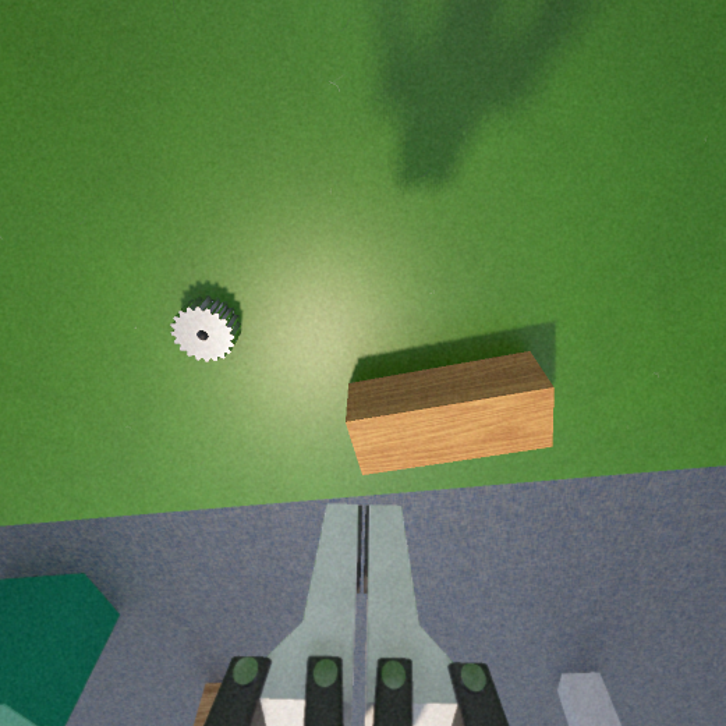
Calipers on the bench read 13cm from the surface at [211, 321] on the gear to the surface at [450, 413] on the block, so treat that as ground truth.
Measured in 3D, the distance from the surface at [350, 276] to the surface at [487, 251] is 7cm.
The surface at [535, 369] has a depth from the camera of 21cm.
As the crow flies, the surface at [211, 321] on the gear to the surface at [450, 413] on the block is 13cm.
